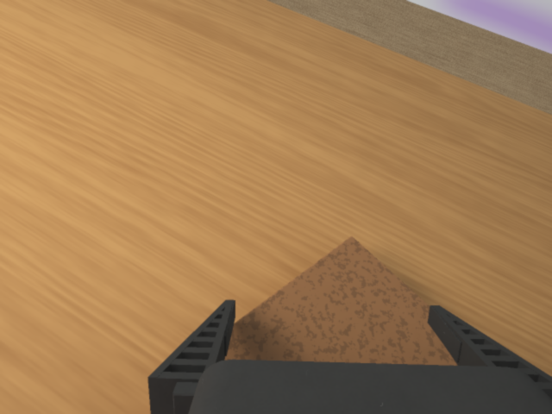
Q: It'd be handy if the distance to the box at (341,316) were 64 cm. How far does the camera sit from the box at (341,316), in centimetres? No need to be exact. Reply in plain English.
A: The camera is 20 cm from the box at (341,316).
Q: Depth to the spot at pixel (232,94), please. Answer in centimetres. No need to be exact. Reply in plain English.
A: About 38 cm from the camera.
